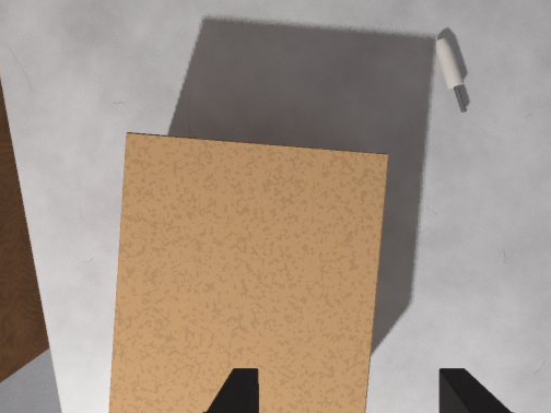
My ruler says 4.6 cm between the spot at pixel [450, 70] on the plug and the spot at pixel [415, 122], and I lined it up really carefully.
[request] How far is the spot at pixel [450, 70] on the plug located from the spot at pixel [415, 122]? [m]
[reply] 0.046m.
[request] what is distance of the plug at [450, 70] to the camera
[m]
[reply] 0.345m.
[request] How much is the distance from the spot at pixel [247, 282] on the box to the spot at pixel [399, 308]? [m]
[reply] 0.148m.
